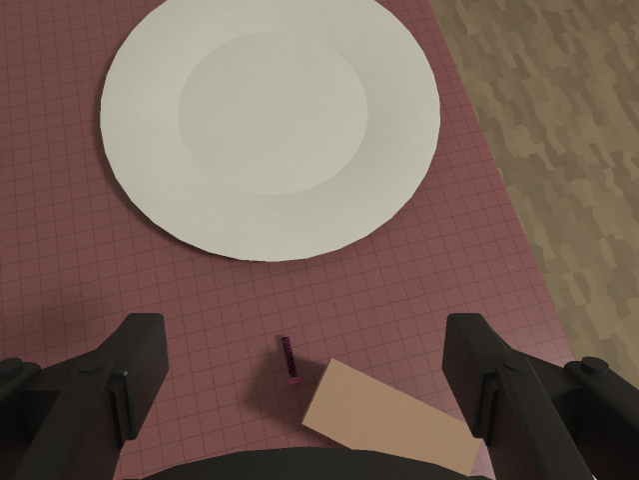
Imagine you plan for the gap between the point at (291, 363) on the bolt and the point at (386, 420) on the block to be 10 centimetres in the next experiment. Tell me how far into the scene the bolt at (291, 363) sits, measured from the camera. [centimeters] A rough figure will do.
The bolt at (291, 363) has a depth from the camera of 32 centimetres.
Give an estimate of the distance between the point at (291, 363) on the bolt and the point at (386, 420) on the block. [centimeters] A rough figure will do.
From the point at (291, 363) on the bolt to the point at (386, 420) on the block it is 8 centimetres.
